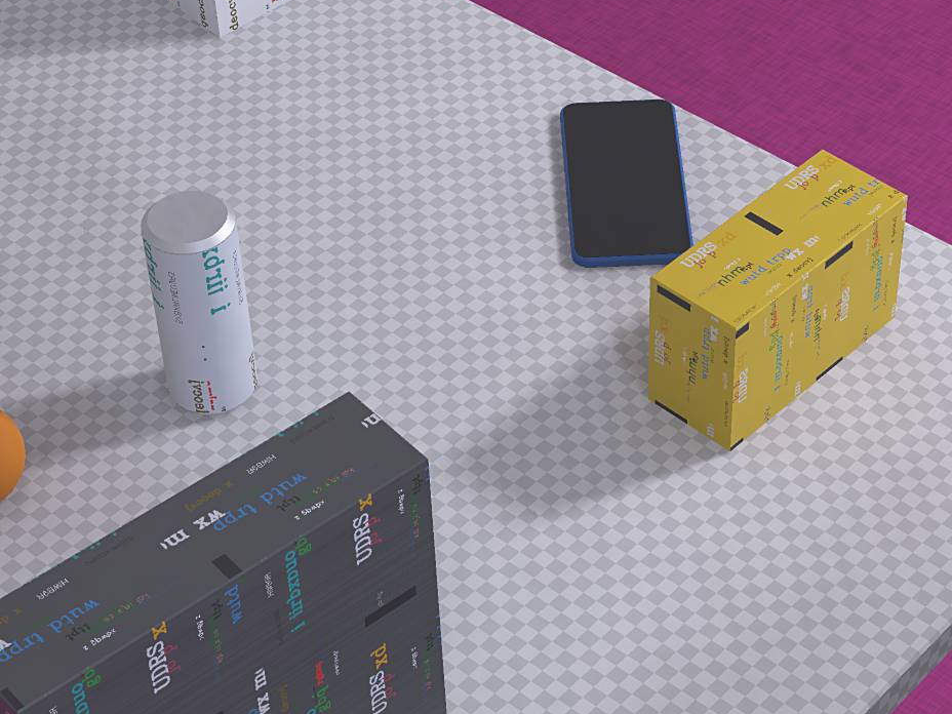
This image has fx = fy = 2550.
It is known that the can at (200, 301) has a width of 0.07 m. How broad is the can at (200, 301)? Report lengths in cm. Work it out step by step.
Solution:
Physical size ≈ 7.0 cm (as stated)
Answer: 7.0 cm
